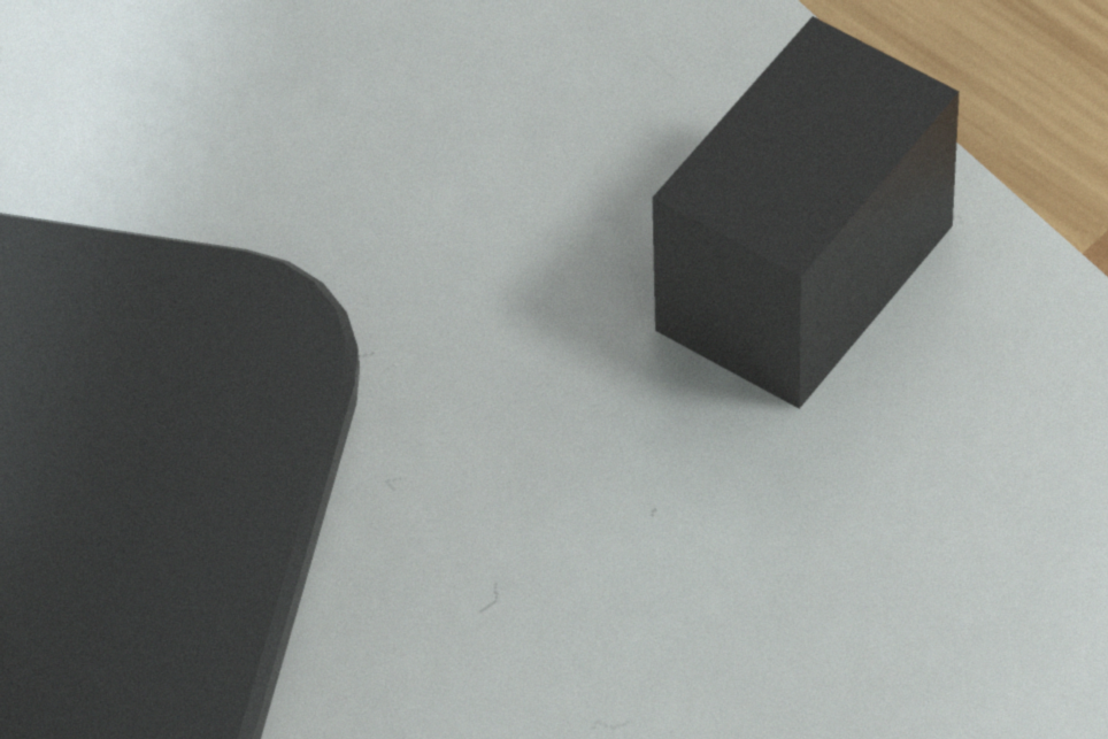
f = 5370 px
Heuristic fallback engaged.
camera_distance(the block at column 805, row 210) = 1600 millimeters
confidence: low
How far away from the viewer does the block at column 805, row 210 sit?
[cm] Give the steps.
Real span: about 6.3 cm
Edge pixels: (688, 347), (919, 71)
Span in pixels = sqrt((919 - 688)^2 + (347 - 71)^2) = 360 px
Distance from the camera = focal length * real span / span in pixels = 5370 * 6.3 / 360 = 94.0 cm
